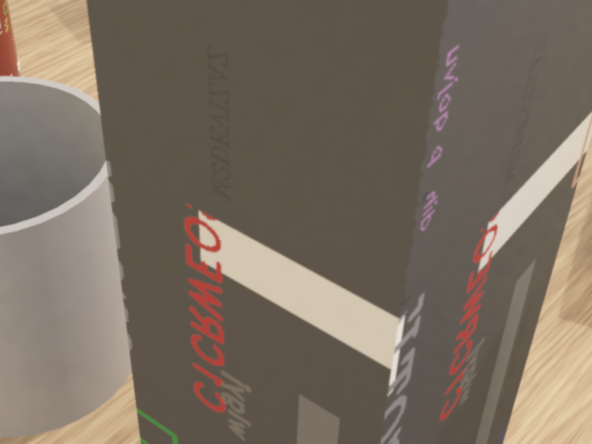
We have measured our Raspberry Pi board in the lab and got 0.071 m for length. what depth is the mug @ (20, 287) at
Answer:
0.281 m
